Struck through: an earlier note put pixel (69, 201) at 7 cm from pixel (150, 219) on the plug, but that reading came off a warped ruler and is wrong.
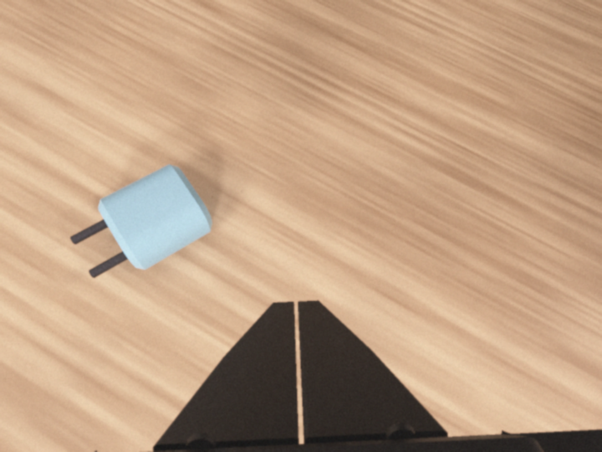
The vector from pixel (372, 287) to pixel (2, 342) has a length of 17 cm.
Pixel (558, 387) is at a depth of 19 cm.
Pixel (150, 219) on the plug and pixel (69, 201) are 6 cm apart.
